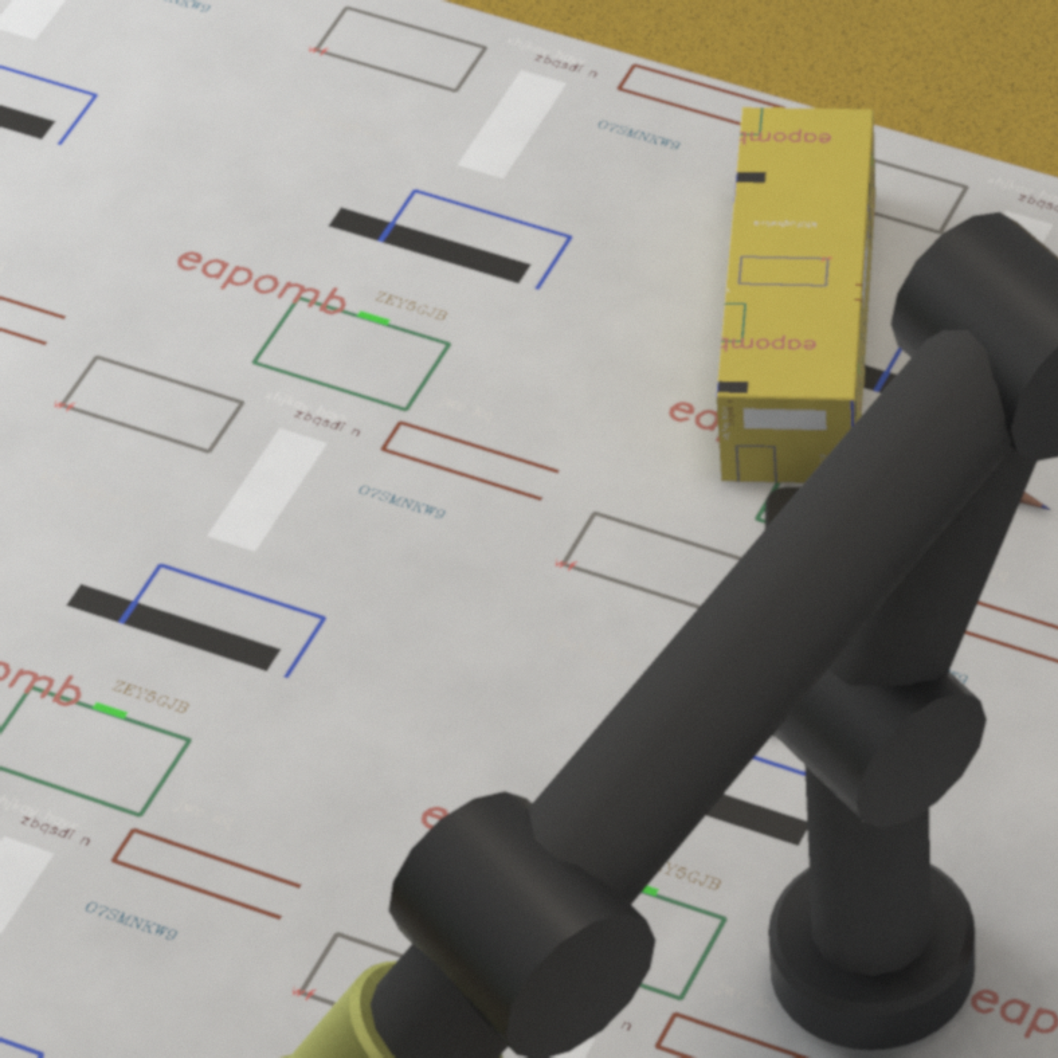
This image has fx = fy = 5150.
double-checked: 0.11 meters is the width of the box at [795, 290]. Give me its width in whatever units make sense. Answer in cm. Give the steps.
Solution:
Physical size ≈ 11.0 cm, as given
There's nothing to calculate: the width is 11.0 cm.
